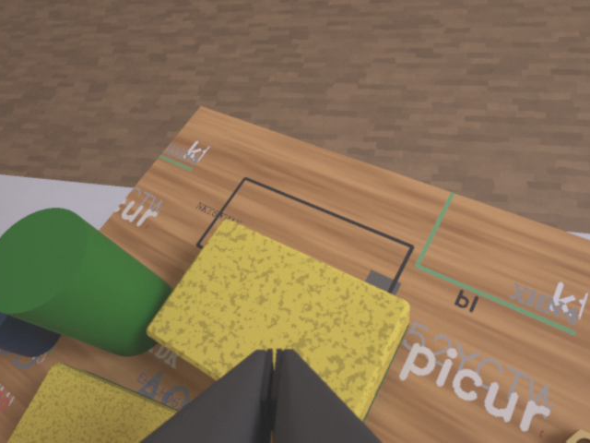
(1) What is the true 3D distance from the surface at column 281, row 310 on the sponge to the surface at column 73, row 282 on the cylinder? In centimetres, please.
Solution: About 8.3 centimetres
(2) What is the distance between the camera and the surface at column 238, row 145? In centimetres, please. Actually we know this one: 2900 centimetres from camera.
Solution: 2900 centimetres can't be right. It looks like about 28 centimetres.
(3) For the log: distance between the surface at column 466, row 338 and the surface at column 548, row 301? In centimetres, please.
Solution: About 4.2 centimetres
